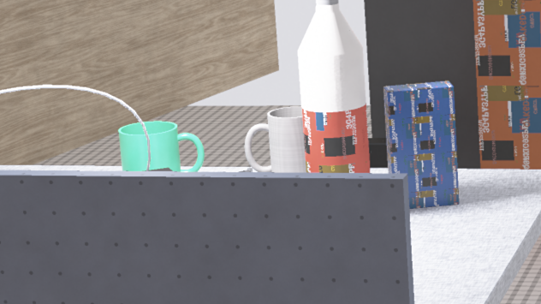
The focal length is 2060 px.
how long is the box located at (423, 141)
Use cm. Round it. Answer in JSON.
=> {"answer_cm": 17}
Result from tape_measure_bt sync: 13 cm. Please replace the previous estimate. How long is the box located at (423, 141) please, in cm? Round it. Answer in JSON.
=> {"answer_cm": 13}
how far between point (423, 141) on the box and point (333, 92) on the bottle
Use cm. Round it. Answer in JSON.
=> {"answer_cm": 12}
